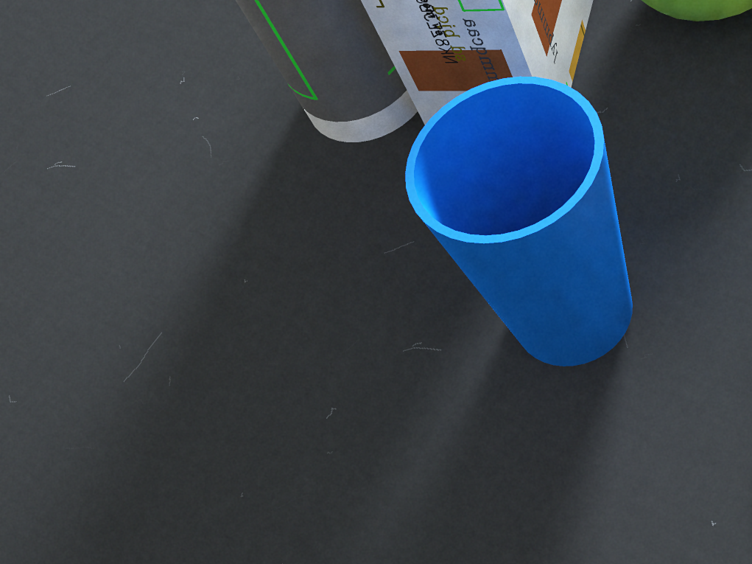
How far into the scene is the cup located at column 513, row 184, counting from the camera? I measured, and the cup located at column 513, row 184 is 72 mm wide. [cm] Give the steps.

Real span = 7.2 cm (as stated)
Opposite edges: (438, 239), (616, 208)
Span in pixels = sqrt((616 - 438)^2 + (239 - 208)^2) = 181 px
Focal length ≈ 1310 px
Depth = focal length * real span / span in pixels = 1310 * 7.2 / 181 = 52.1 cm
